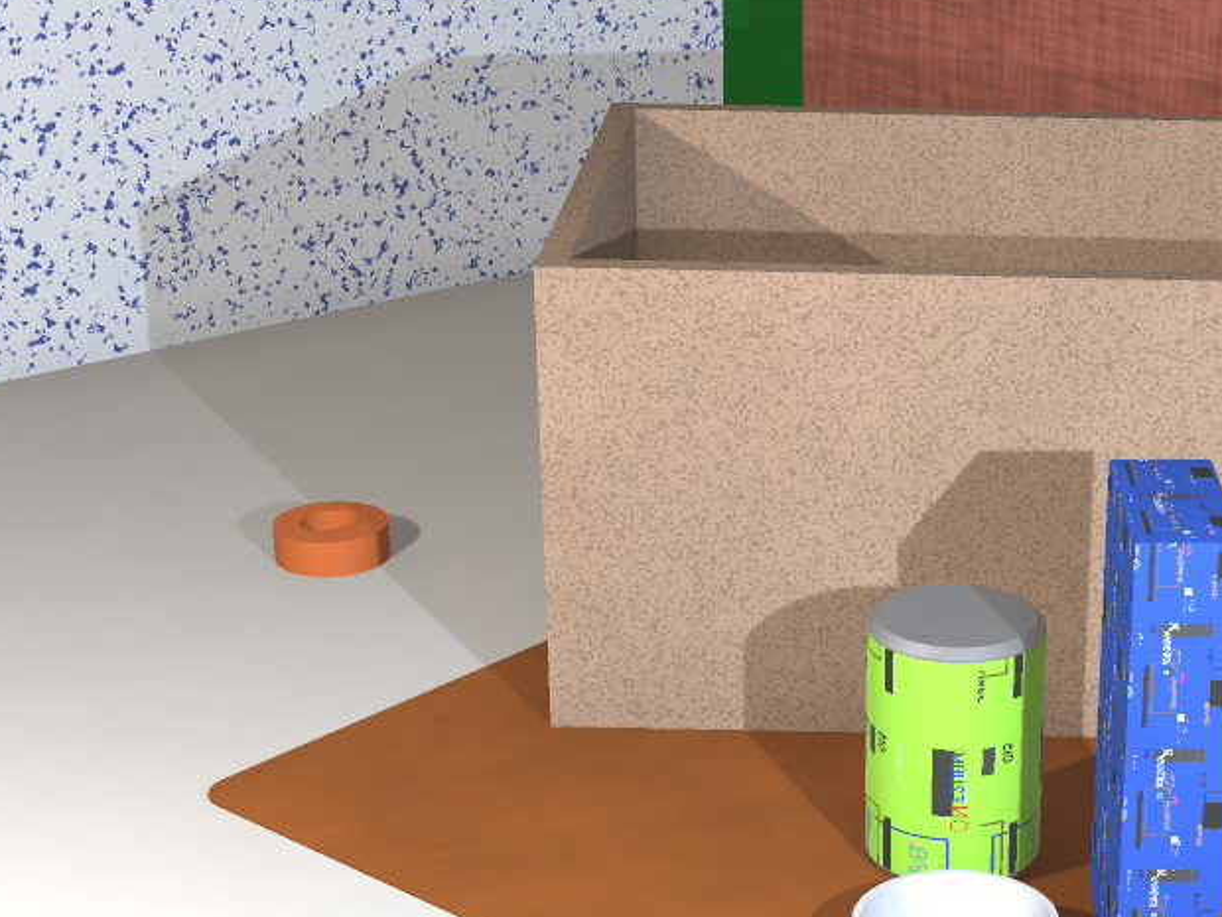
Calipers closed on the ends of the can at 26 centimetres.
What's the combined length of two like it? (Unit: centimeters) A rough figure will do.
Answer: 52 centimetres
